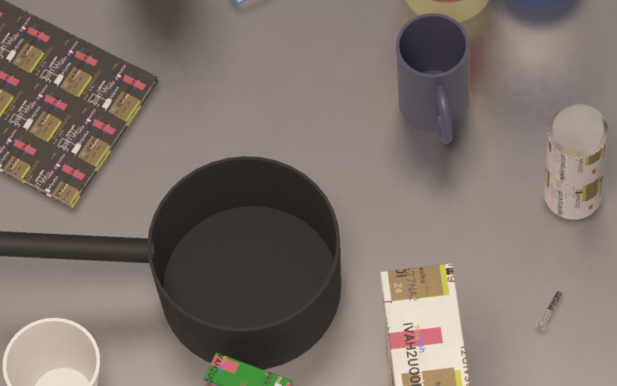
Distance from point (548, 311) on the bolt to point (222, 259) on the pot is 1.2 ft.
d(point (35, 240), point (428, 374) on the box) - 1.6 ft
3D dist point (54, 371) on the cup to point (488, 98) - 1.9 ft
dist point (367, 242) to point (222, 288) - 0.6 ft
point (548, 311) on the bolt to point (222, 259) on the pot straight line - 1.2 ft
